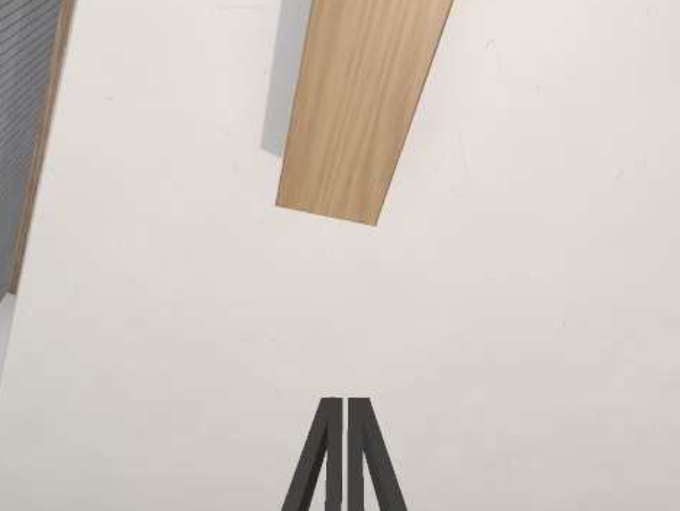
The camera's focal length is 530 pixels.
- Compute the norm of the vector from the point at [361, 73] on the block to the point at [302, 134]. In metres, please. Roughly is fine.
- approx. 0.04 m
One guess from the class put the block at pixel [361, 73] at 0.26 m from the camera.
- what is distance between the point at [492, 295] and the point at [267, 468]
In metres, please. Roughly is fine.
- approx. 0.34 m
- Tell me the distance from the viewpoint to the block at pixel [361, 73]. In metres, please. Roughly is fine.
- approx. 0.25 m
